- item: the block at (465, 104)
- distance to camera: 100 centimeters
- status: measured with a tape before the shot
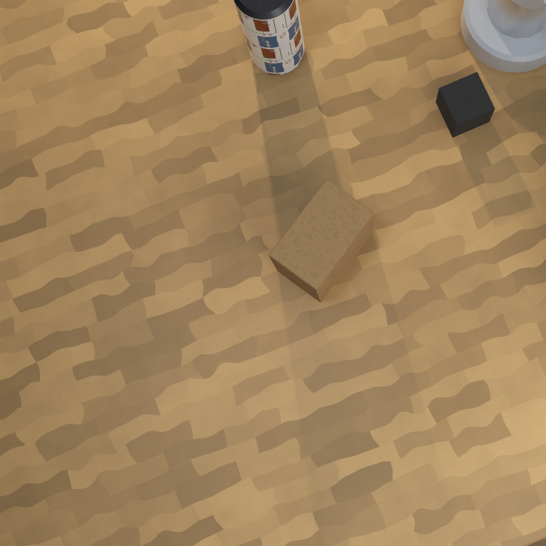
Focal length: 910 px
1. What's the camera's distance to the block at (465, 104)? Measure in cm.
100 centimeters.
